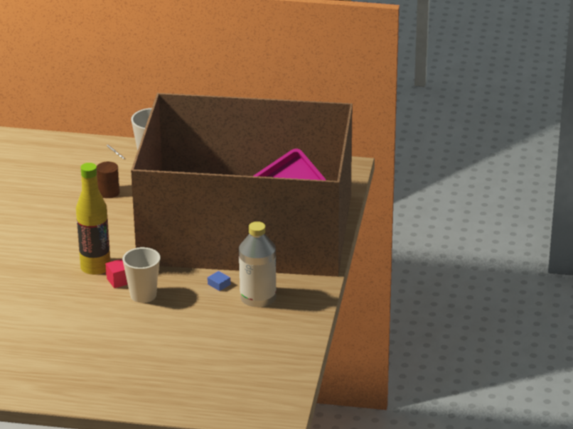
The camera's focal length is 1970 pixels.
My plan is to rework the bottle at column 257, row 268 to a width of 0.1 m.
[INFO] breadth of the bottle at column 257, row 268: 0.07 m
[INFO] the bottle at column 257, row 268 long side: 0.17 m
